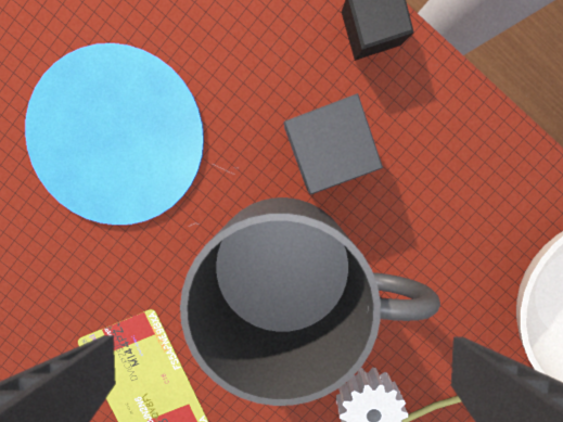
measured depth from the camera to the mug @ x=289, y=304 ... 10 in
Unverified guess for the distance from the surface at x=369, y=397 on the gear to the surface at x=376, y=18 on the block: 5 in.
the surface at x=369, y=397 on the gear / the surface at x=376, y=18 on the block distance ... 8 in
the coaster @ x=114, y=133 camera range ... 10 in
